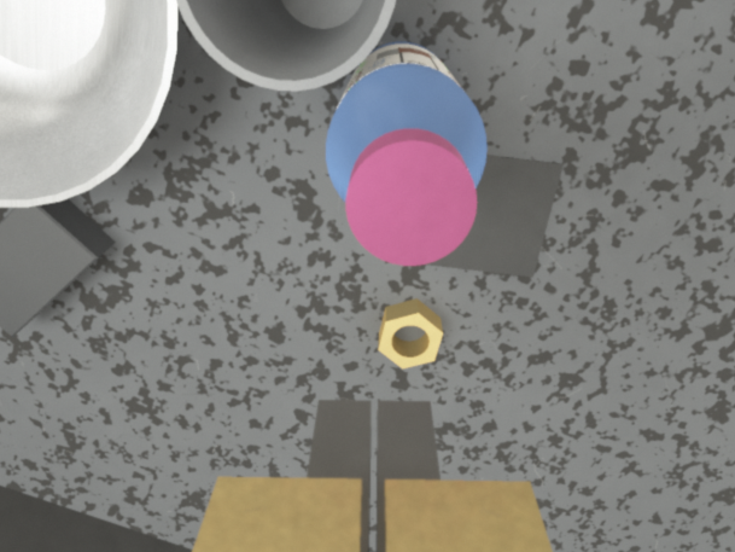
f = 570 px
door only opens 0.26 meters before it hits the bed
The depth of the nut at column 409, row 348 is 0.325 meters.
